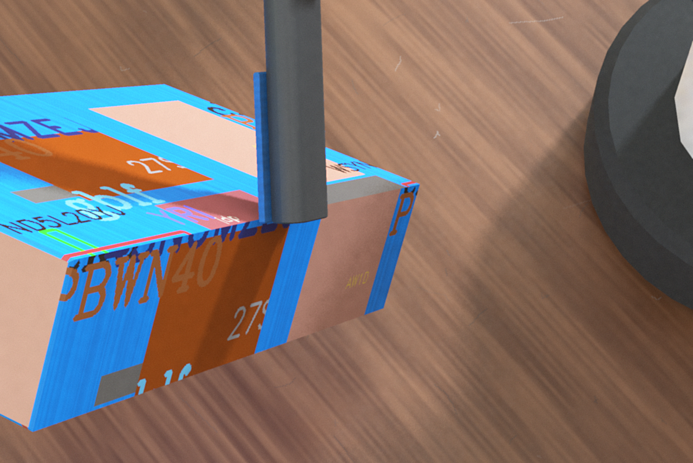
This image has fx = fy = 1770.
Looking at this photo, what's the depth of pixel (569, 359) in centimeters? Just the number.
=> 54.6
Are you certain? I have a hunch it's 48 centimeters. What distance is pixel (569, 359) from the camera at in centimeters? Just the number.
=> 54.6
